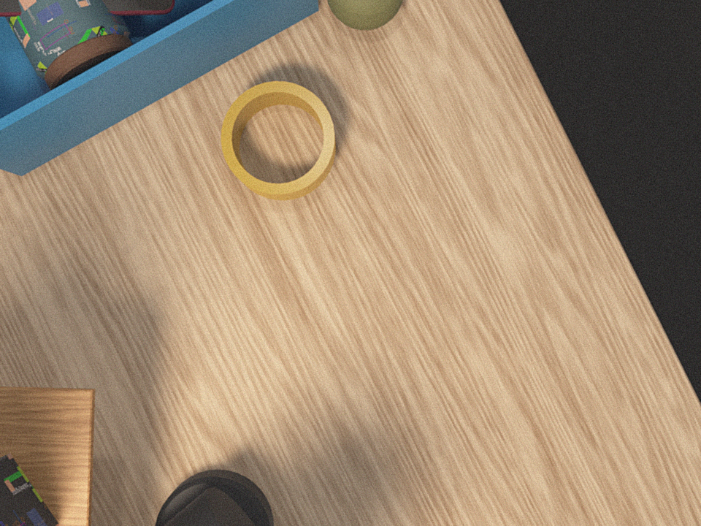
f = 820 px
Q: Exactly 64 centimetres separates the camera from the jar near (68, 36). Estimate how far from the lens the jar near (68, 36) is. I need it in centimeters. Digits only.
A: 64
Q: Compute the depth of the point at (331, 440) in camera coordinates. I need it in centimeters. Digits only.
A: 71.8
